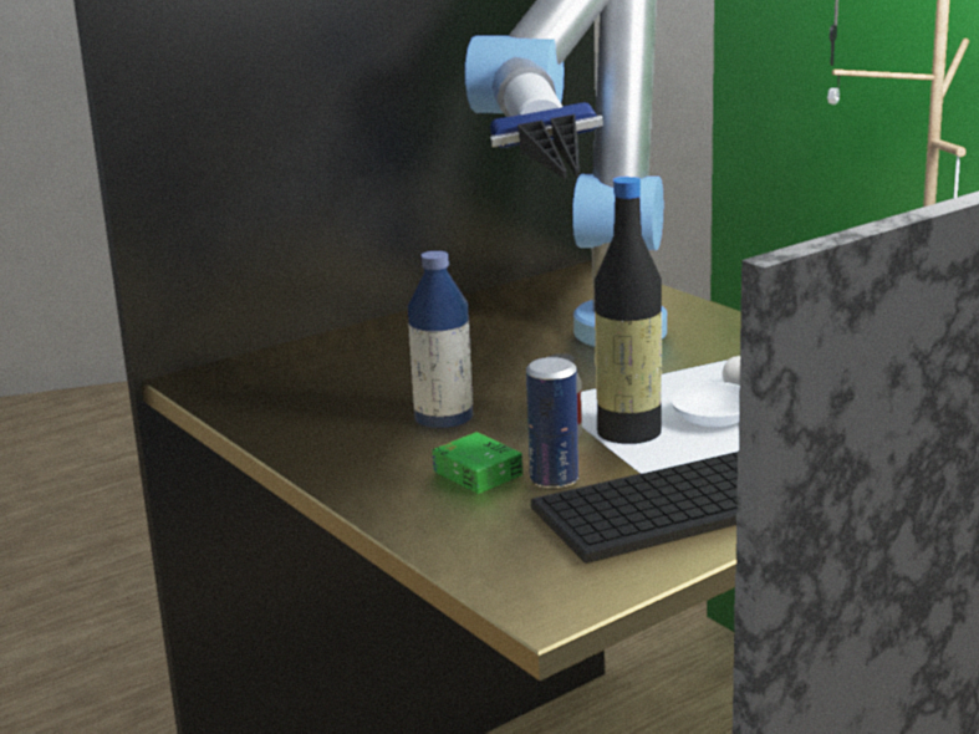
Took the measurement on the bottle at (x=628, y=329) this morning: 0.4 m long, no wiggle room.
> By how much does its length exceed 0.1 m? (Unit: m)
0.3 m
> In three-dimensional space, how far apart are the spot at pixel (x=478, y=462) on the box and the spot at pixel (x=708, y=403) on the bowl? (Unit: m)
0.4 m
